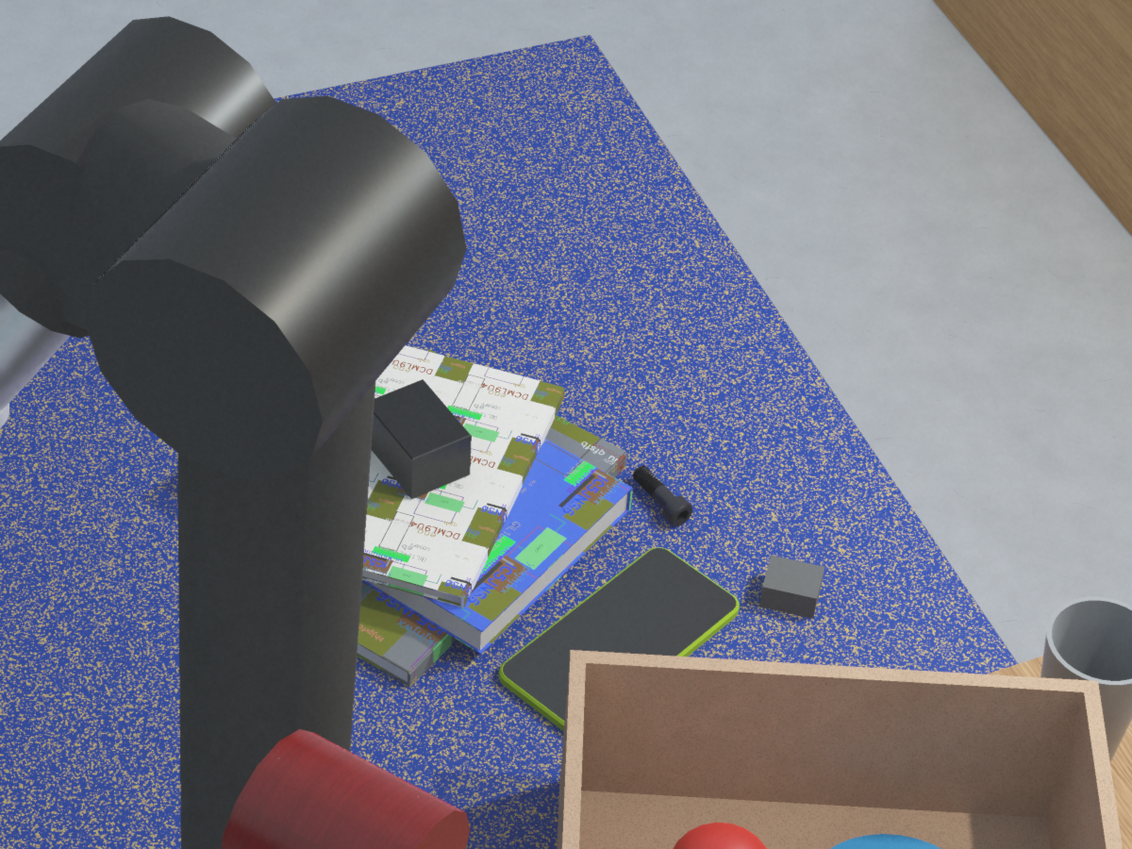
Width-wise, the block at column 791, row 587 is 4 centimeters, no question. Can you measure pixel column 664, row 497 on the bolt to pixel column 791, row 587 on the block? 13 centimeters
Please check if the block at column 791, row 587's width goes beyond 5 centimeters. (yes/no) no
